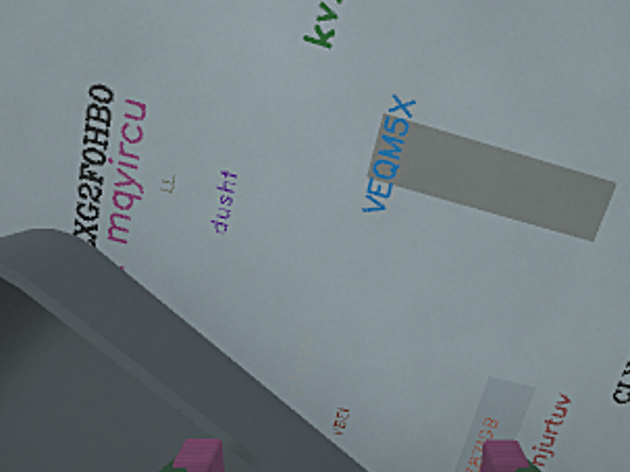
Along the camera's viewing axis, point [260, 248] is 181 mm out.
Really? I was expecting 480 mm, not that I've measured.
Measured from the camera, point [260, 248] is 181 mm away.
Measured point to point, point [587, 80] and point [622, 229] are 47 mm apart.
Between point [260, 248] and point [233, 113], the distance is 41 mm.
